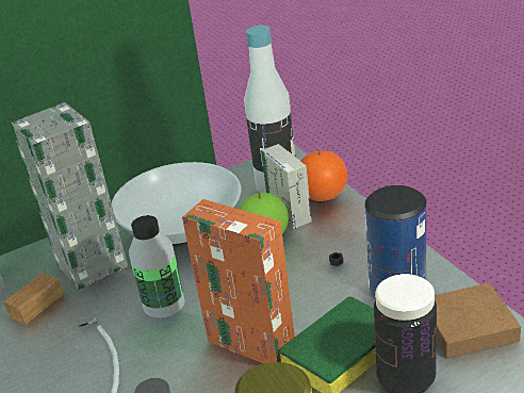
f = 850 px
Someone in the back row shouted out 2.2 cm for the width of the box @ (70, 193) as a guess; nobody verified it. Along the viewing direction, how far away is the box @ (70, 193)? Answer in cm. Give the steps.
Actual span ≈ 8.6 cm
Edges: (38, 206), (105, 184)
Span in the image = √((105 - 38)² + (206 - 184)²) = 71 px
Depth = focal length · actual span / span in the image = 850 · 8.6 / 71 = 103.0 cm
